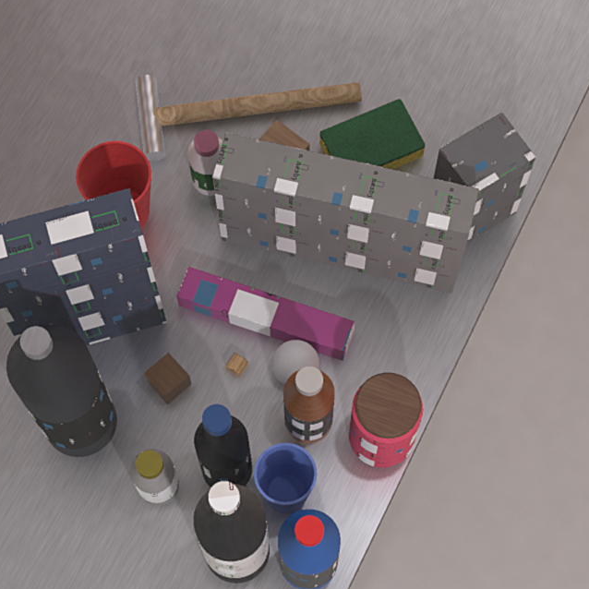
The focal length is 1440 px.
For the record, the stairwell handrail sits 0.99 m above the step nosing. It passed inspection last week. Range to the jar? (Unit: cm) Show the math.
True size ≈ 7.6 cm
Edge pixels: (350, 415), (419, 424)
Size in pixels = √((419 - 350)² + (424 - 415)²) = 70 px
Distance = focal length · true size / size in pixels = 1440 · 7.6 / 70 = 156.3 cm
